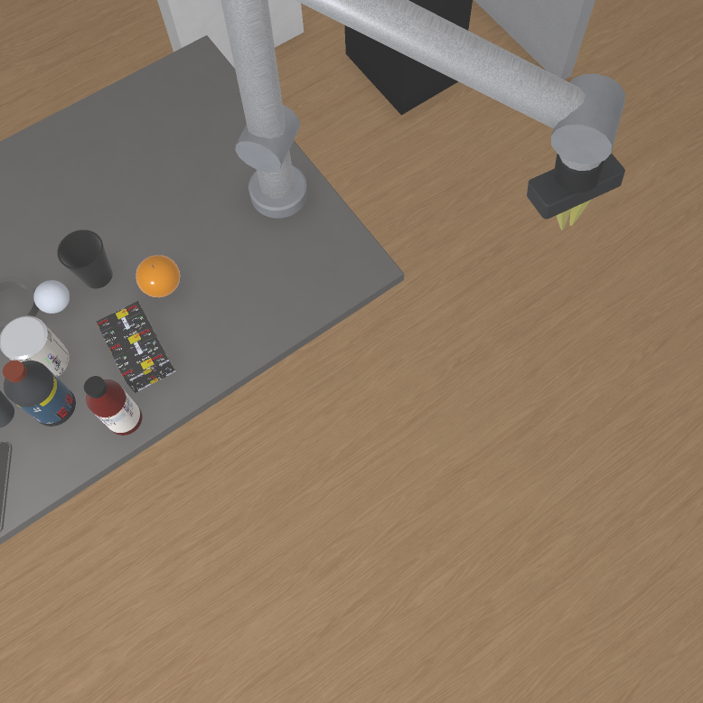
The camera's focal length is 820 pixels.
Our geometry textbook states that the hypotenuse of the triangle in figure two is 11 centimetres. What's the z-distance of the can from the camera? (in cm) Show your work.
True size: about 11.2 cm
Endpoints: (2, 331), (68, 355)
Apparent size = sqrt((68 - 2)^2 + (355 - 331)^2) = 70 px
Depth = focal length * true size / apparent size = 820 * 11.2 / 70 = 131.2 cm
